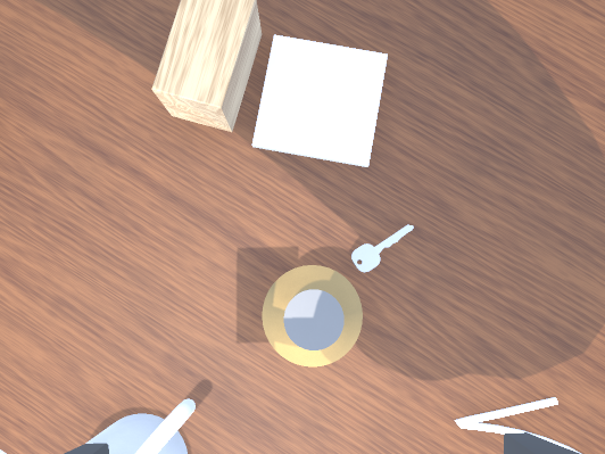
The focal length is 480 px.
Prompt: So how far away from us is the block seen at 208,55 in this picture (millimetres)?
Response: 328 mm.

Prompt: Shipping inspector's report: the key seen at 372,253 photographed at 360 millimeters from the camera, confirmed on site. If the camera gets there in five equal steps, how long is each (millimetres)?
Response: 72 mm.

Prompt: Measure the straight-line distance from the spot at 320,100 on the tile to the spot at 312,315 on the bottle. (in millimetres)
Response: 197 mm.

